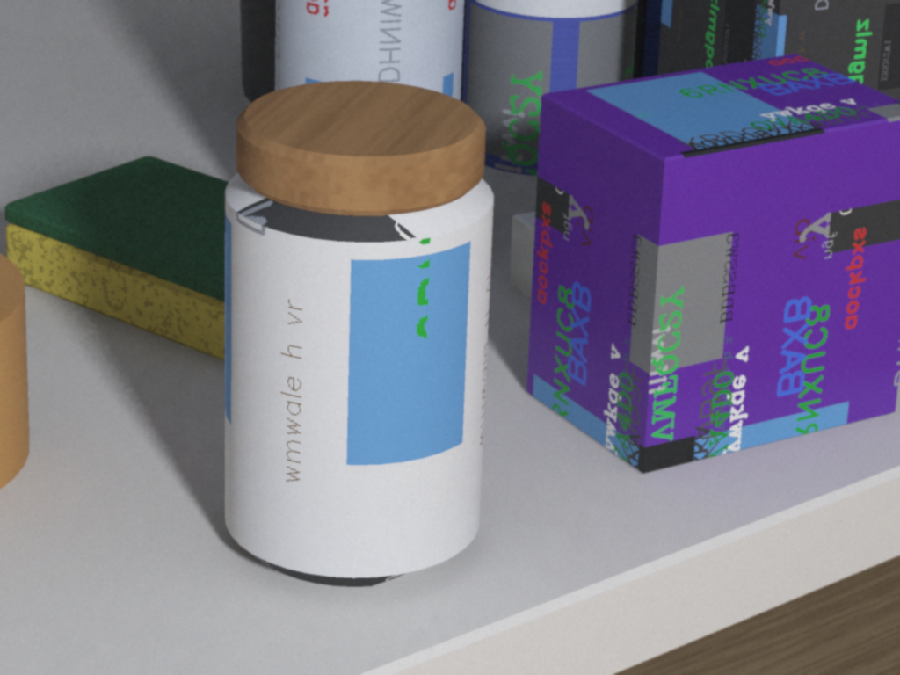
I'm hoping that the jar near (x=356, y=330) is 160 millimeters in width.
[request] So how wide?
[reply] Just about 65 millimeters.
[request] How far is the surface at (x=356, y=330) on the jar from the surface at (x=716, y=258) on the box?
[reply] About 128 millimeters, straight-line.
